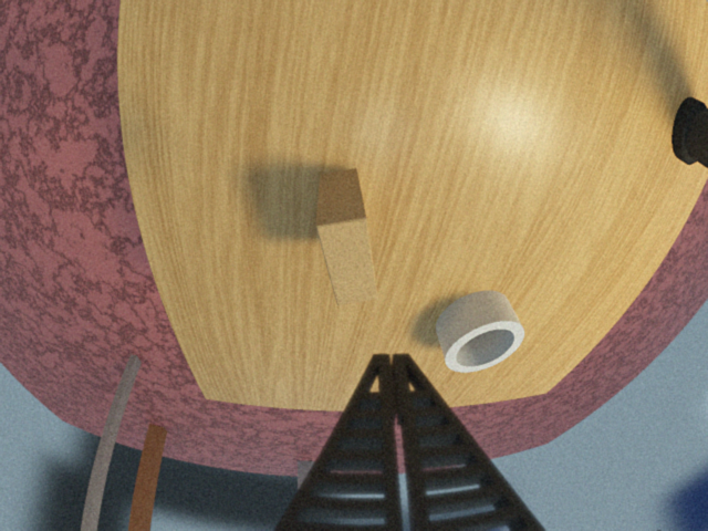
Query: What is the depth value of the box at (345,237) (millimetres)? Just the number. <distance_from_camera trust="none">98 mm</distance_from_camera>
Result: 174
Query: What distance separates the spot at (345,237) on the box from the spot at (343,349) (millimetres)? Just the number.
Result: 240
